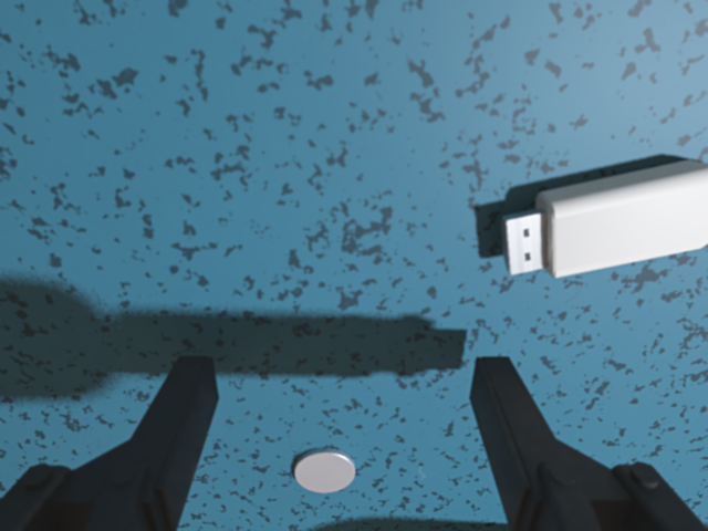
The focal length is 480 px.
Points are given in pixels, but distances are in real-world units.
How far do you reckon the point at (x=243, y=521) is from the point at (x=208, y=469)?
2.8 cm.
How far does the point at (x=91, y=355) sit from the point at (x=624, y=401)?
15.2 cm.
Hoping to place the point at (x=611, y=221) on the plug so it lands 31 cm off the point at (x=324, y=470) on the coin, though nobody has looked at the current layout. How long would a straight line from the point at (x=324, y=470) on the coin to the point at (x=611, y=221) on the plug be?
10.9 cm.
